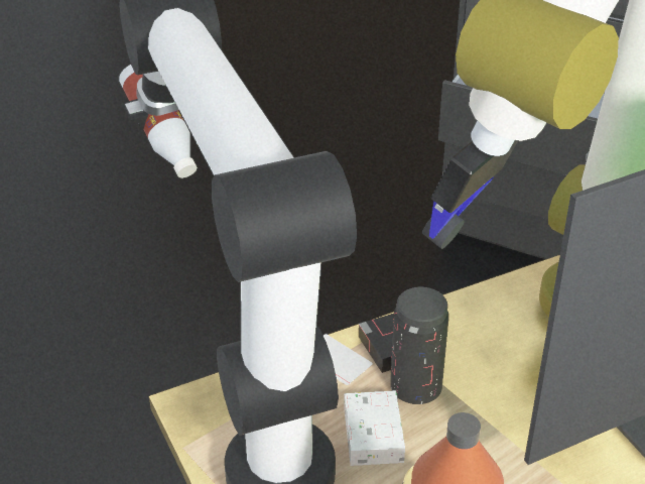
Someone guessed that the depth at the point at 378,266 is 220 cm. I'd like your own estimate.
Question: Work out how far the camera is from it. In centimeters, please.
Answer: about 271.6 centimeters

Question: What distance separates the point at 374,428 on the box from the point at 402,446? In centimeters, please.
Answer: about 4.4 centimeters

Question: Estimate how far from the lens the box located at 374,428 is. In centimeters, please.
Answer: about 137.5 centimeters

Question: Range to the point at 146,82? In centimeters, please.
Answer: about 152.4 centimeters

